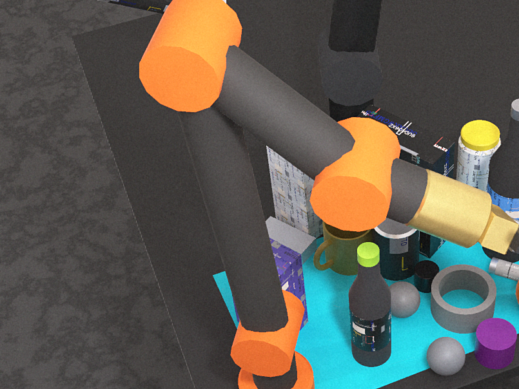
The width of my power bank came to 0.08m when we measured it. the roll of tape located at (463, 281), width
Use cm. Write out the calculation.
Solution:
Depth ≈ 149.5 cm
Edge pixels: (430, 297), (494, 300)
Apparent size = sqrt((494 - 430)^2 + (300 - 297)^2) = 64 px
Focal length ≈ 990 px
True size = depth * apparent size / focal length = 149.5 * 64 / 990 = 9.7 cm
